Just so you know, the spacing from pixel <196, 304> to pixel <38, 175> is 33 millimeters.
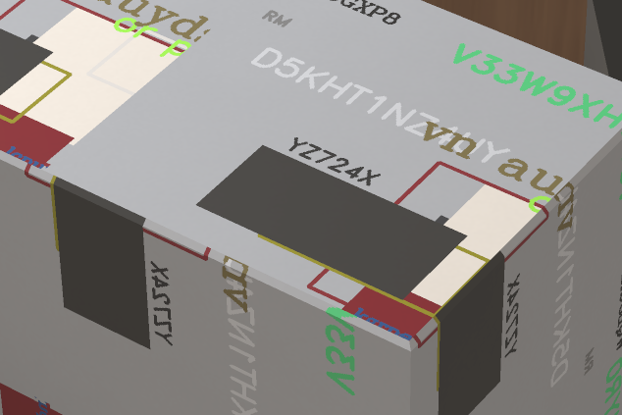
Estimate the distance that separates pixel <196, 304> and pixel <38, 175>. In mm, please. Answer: The stated value is 33 millimeters.
